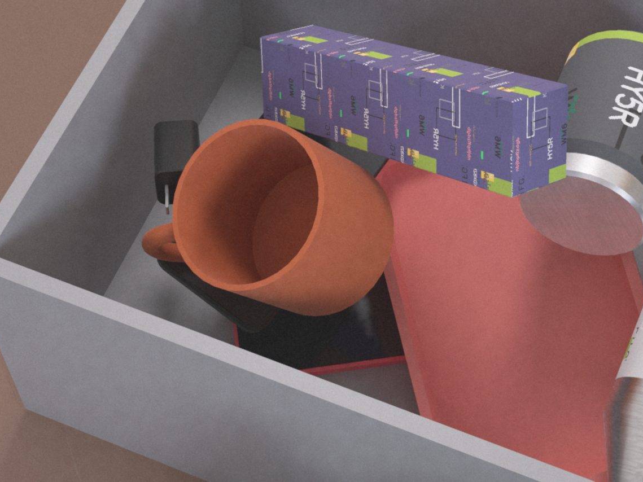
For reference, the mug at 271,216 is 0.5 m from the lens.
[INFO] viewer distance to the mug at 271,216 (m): 0.5
